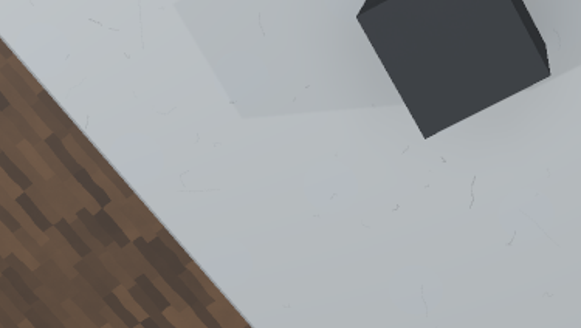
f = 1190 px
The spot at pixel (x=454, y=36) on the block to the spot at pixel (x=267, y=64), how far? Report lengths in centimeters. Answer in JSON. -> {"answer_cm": 9}
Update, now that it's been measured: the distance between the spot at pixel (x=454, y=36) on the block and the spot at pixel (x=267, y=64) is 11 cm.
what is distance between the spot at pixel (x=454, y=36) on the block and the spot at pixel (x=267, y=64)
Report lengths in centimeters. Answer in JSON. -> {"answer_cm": 11}
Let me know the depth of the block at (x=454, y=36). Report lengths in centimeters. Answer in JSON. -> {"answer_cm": 48}
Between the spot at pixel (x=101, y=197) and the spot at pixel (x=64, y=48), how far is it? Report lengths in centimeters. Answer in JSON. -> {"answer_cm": 91}
